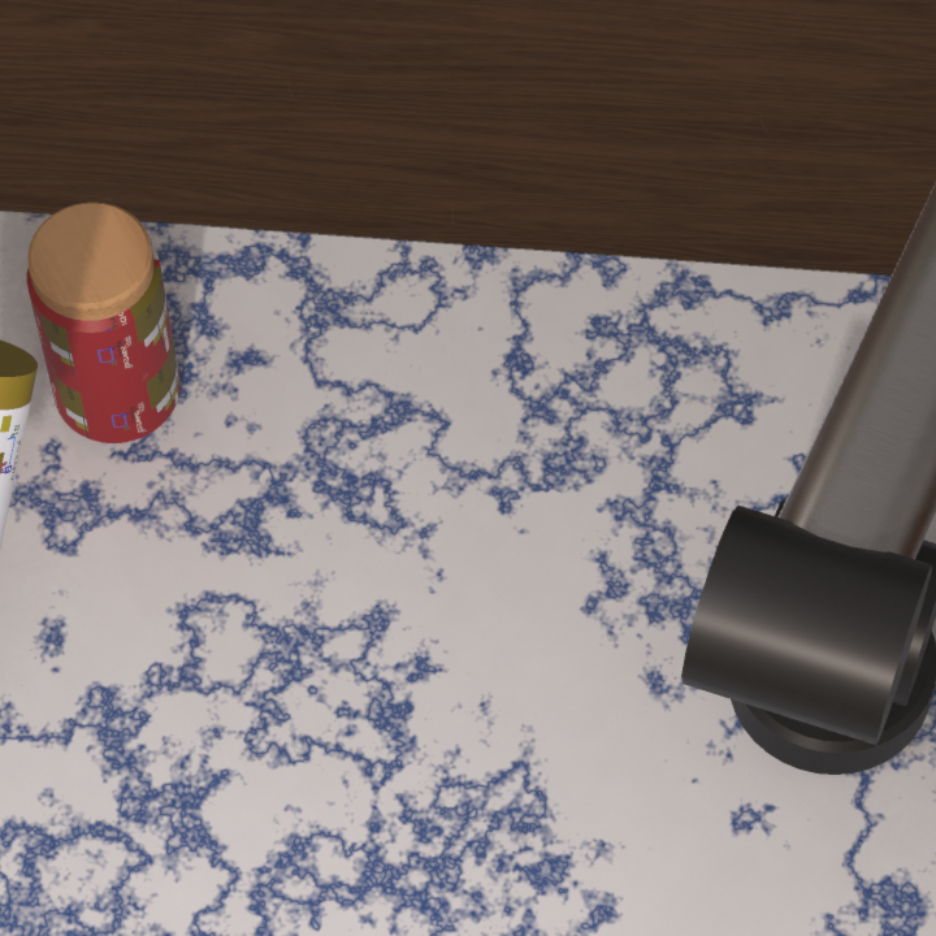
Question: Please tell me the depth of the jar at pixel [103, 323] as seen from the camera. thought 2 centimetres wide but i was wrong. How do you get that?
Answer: Actual span ≈ 6.3 cm
Edges: (40, 336), (167, 308)
Apparent span = √((167 − 40)² + (336 − 308)²) = 130 px
Focal length ≈ 3590 px
Depth = focal length × actual span ÷ apparent span = 3590 × 6.3 ÷ 130 = 174.0 cm
